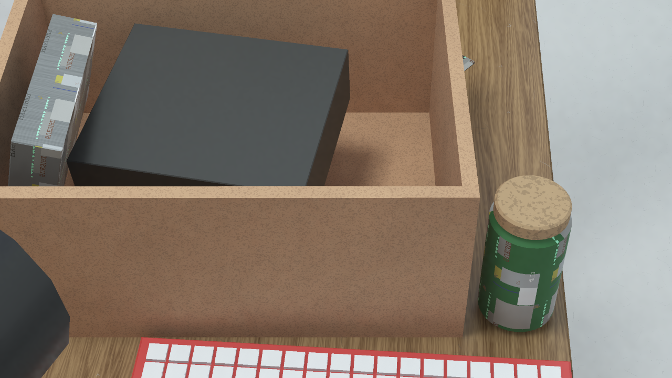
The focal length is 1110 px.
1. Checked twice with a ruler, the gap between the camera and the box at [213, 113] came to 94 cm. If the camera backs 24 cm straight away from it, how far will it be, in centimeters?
118 cm
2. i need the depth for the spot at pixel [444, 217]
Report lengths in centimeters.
roughly 83.6 cm
